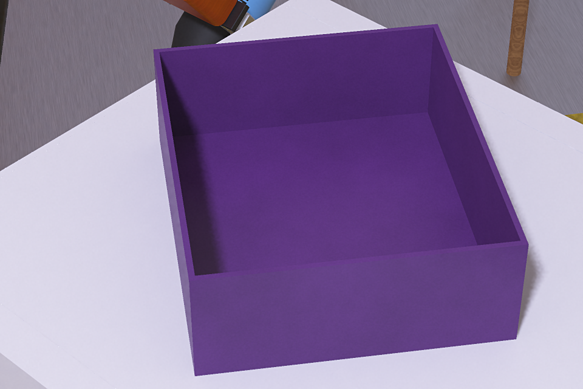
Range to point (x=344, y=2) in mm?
Relative to the camera, point (x=344, y=2) sits at a depth of 3118 millimetres.
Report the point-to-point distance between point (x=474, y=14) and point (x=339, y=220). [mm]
The direct distance between point (x=474, y=14) and point (x=339, y=220) works out to 2466 millimetres.
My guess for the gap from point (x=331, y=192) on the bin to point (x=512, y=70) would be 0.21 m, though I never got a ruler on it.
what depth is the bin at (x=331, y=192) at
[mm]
The camera sees the bin at (x=331, y=192) at a depth of 683 millimetres.
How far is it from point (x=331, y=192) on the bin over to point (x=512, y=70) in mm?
The vector from point (x=331, y=192) on the bin to point (x=512, y=70) has a length of 2276 millimetres.
